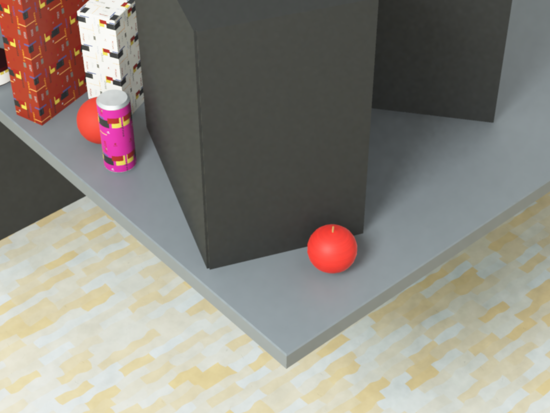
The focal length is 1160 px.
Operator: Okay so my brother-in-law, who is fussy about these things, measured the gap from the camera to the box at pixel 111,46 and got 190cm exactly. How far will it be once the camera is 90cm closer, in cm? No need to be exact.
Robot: 100cm
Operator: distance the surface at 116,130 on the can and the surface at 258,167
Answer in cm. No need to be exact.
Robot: Roughly 31cm
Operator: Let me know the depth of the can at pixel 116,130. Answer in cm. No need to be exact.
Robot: Roughly 183cm
